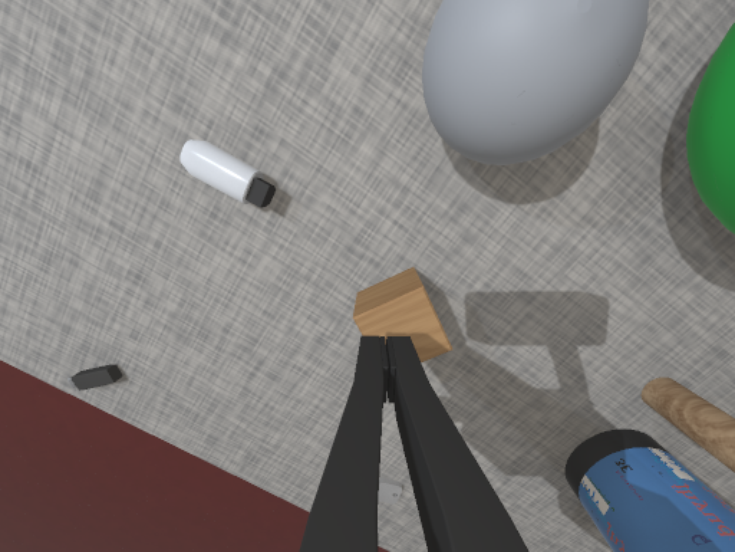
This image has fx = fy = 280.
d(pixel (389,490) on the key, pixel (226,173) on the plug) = 24.6 centimetres
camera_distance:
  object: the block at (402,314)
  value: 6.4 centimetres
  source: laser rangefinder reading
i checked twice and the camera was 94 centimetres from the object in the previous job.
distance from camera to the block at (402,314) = 6.4 centimetres
